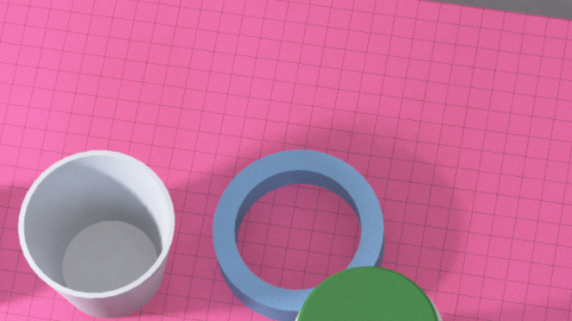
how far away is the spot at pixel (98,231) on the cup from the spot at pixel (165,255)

Approx. 0.1 m

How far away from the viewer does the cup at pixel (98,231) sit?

Approx. 2.1 m

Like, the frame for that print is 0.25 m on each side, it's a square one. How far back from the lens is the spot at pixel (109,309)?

Approx. 2.04 m

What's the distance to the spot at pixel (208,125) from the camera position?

Approx. 2.12 m

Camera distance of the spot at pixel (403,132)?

Approx. 2.11 m

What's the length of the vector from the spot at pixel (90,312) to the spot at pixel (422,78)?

Approx. 0.25 m

